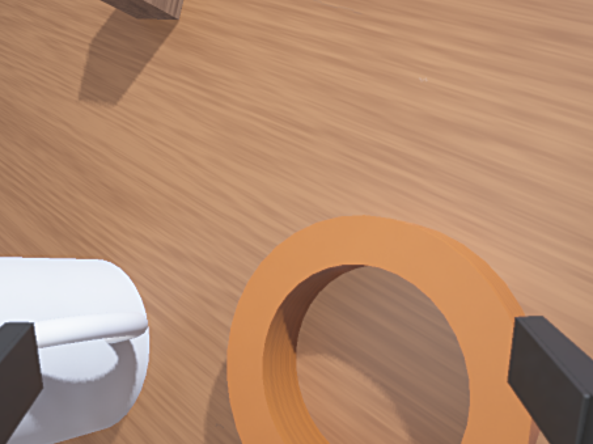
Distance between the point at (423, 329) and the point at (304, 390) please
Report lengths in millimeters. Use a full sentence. The point at (423, 329) and the point at (304, 390) are 57 mm apart.
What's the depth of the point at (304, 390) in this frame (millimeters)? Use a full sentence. In camera coordinates, the point at (304, 390) has a depth of 224 mm.
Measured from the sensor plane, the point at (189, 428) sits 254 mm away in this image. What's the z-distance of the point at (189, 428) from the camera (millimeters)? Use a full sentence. The depth of the point at (189, 428) is 254 mm.
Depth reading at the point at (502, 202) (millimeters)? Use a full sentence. The z-distance from the camera to the point at (502, 202) is 189 mm.
